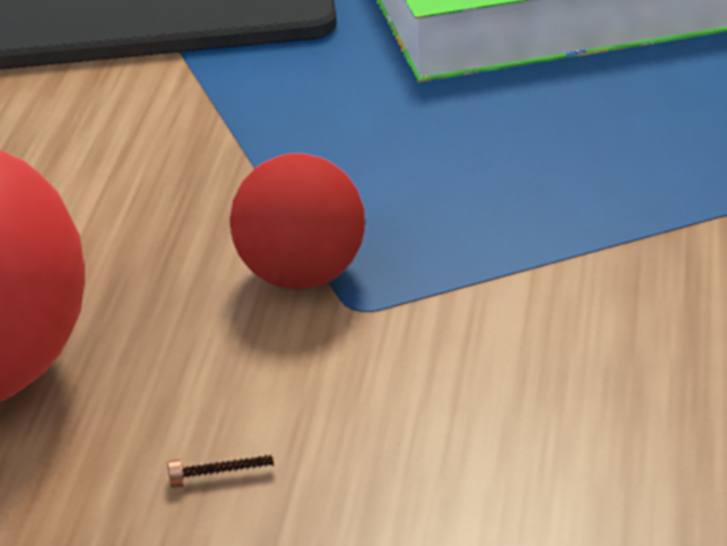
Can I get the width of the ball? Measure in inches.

1.6 in

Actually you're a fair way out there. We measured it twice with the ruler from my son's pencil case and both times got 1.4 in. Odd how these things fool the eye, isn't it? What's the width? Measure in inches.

1.4 in

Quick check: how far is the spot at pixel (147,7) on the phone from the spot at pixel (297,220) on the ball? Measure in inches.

7 in

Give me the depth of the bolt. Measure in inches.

18.6 in

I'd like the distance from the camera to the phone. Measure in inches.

26.2 in

